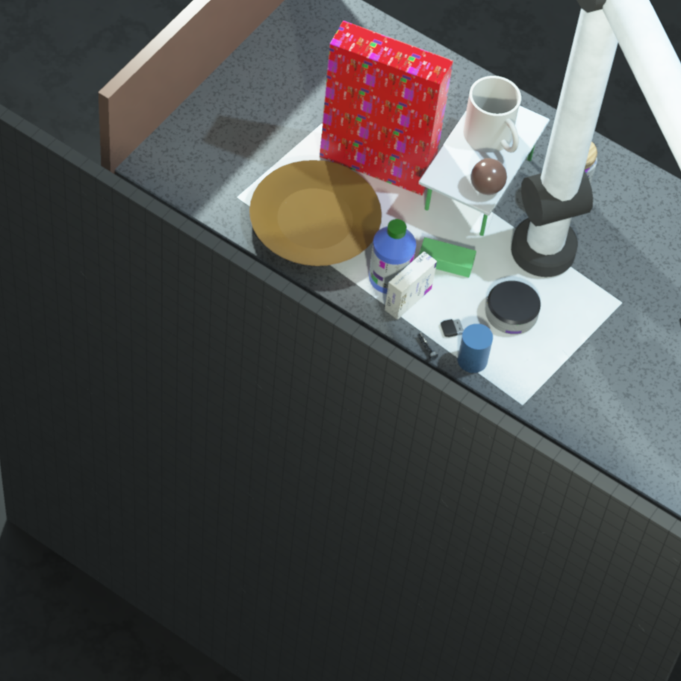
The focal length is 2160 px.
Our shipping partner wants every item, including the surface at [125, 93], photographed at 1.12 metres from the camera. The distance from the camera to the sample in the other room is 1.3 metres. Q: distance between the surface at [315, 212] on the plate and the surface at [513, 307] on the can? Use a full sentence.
The Euclidean distance from the surface at [315, 212] on the plate to the surface at [513, 307] on the can measures 0.37 metres.
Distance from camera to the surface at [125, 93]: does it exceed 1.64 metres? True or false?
True.
